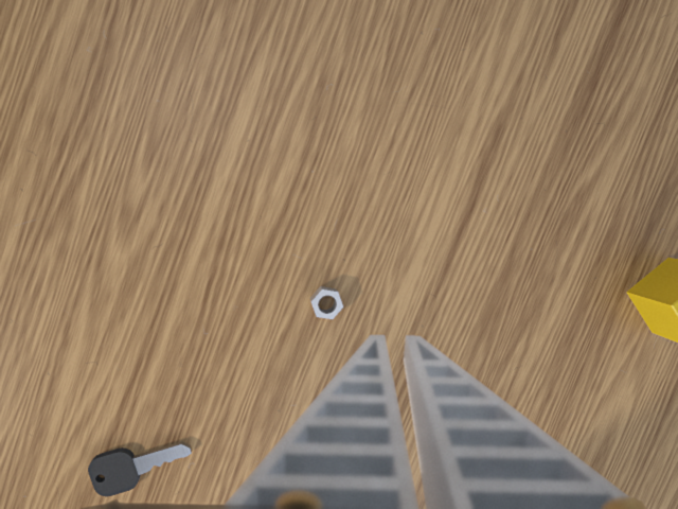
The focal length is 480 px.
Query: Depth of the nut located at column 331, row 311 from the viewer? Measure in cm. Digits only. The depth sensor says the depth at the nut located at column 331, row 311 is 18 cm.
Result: 18
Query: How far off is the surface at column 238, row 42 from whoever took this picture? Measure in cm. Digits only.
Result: 16.5
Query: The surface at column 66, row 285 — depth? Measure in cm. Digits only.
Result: 16.7
